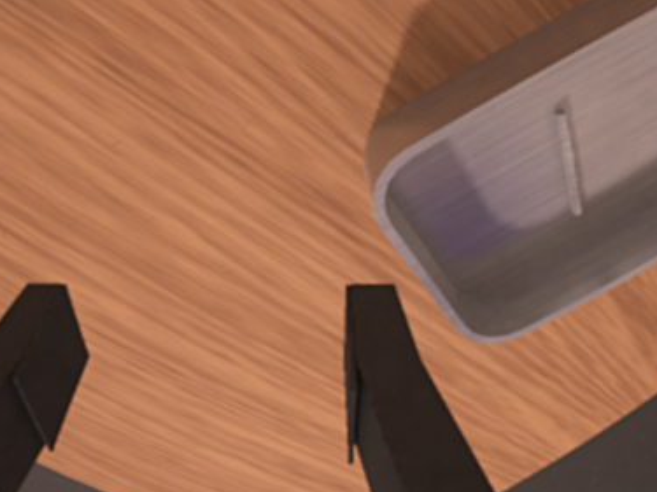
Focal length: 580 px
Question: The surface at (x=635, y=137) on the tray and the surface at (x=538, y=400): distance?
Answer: 16 centimeters.

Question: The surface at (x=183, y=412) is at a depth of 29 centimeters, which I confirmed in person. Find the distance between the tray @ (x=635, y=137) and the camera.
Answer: 20 centimeters.

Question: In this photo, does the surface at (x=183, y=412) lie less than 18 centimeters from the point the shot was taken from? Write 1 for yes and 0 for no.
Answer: 0

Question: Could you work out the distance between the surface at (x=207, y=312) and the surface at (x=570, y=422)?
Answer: 23 centimeters.

